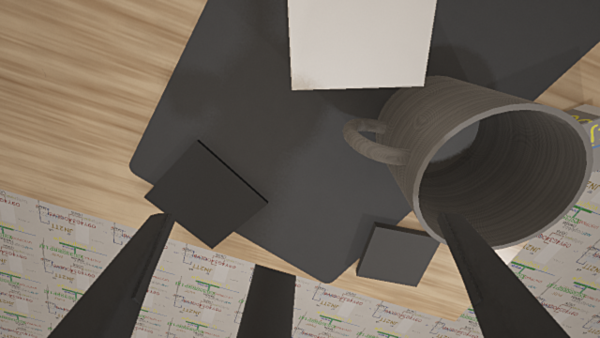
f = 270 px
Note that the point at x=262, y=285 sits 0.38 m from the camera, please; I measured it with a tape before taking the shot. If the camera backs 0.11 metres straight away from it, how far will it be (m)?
That would be 0.49 metres.
